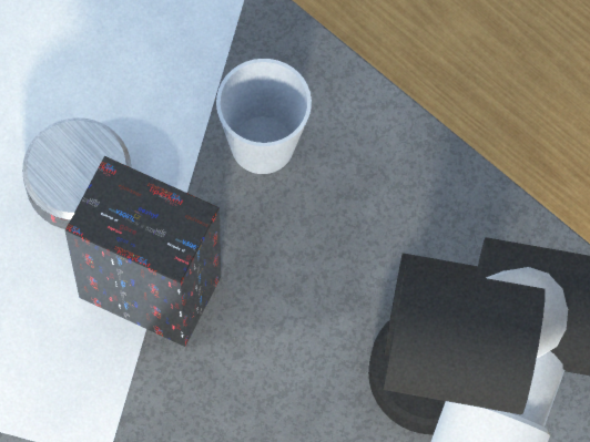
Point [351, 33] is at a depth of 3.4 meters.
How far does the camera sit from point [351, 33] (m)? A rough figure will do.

3.4 meters

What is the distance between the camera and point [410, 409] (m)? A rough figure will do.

2 meters

